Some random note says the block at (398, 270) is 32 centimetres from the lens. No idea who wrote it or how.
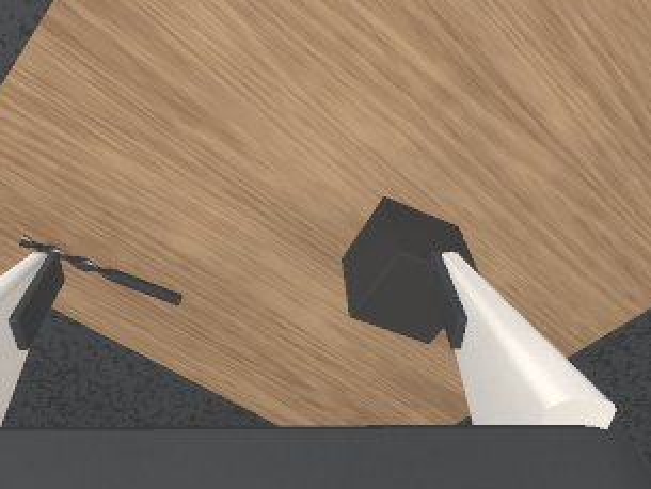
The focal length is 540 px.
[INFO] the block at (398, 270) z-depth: 24 centimetres
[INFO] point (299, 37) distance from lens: 22 centimetres
